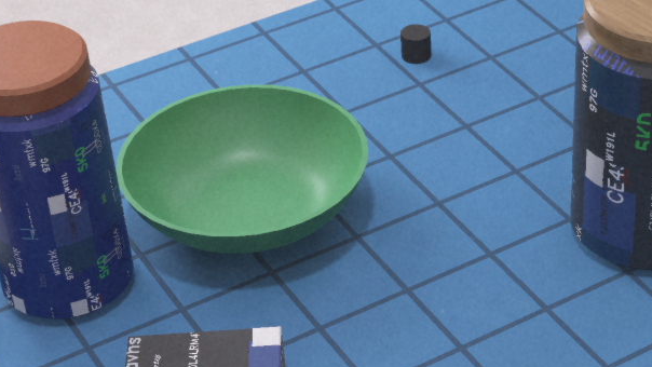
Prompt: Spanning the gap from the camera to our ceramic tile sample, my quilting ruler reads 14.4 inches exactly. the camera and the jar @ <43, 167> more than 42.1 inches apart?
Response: nope

